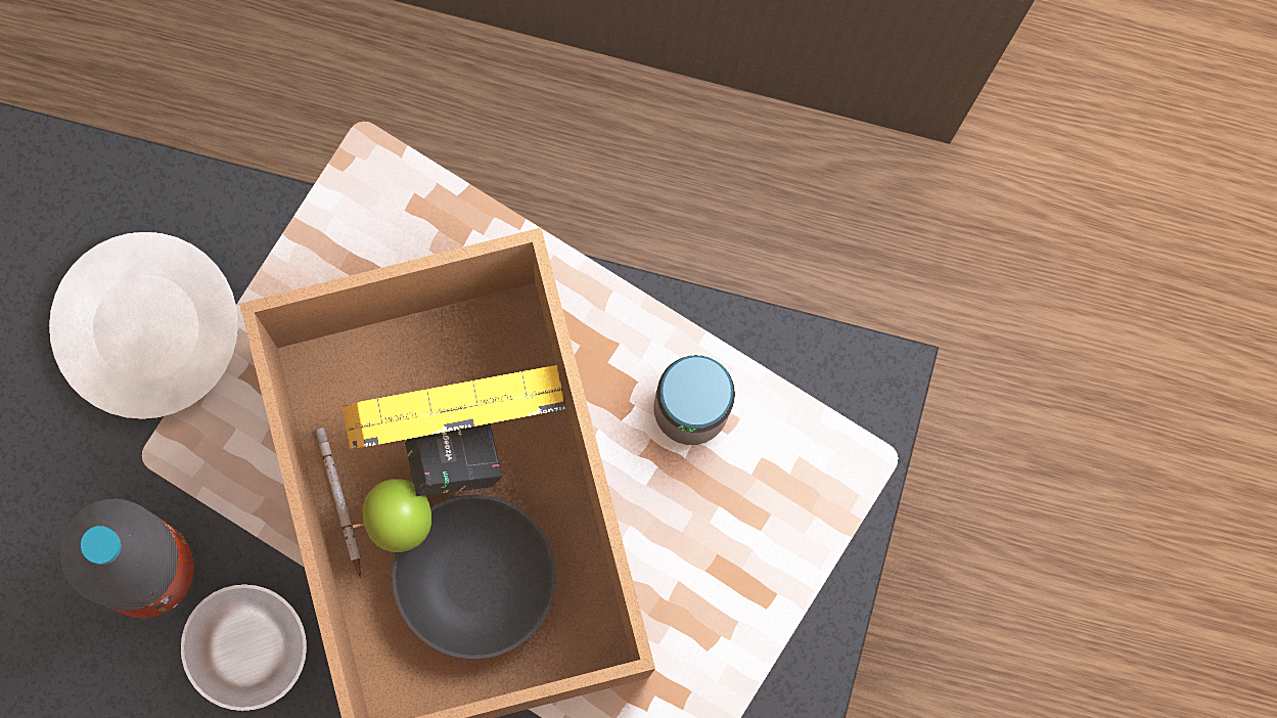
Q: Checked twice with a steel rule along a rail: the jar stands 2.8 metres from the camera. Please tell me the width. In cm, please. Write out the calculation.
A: Distance from the camera = 280.0 cm (your figure)
Edge pixels: (656, 390), (731, 409)
Size in the image = sqrt((731 - 656)^2 + (409 - 390)^2) = 77 px
Focal length ≈ 3200 px
True size = distance from the camera * size in the image / focal length = 280.0 * 77 / 3200 = 6.7 cm
